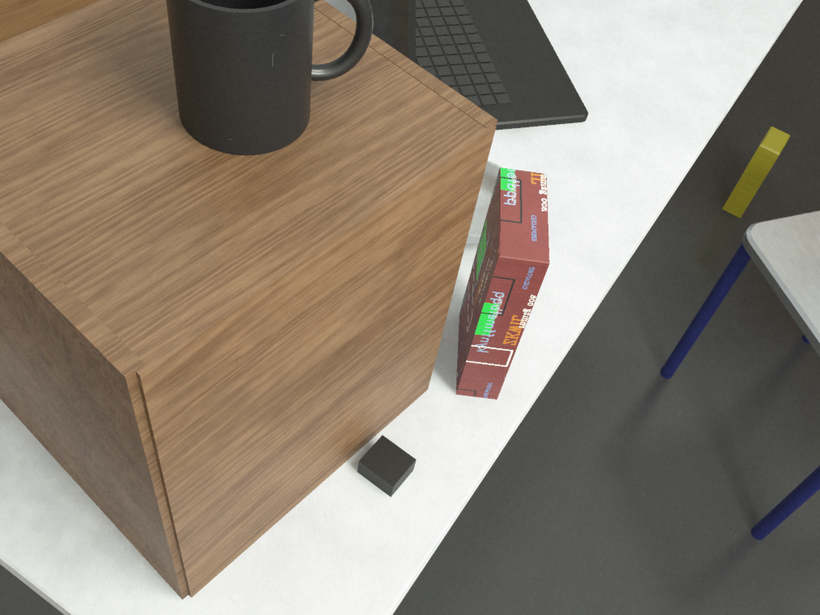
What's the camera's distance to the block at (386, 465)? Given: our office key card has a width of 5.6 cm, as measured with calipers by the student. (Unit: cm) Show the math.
Actual size ≈ 3.9 cm
Endpoints: (367, 451), (404, 479)
Size in the image = √((404 − 367)² + (479 − 451)²) = 46 px
Focal length ≈ 880 px
Distance = focal length × actual size / size in the image = 880 × 3.9 / 46 = 74.6 cm
